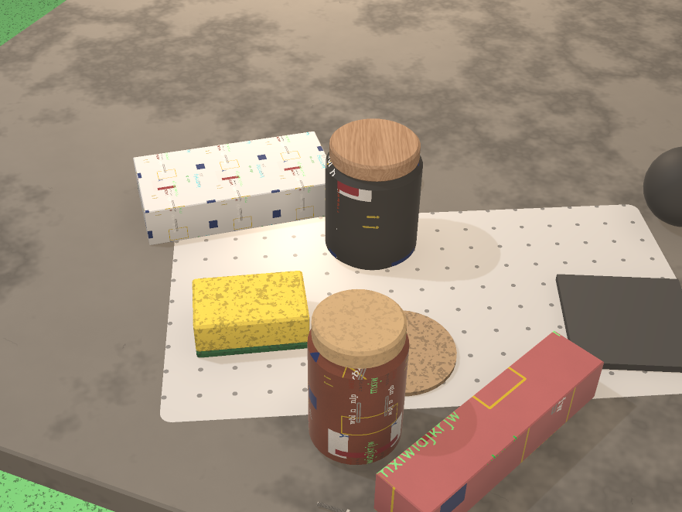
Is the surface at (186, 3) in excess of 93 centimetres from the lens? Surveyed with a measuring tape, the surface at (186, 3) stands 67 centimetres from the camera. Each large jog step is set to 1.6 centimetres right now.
no
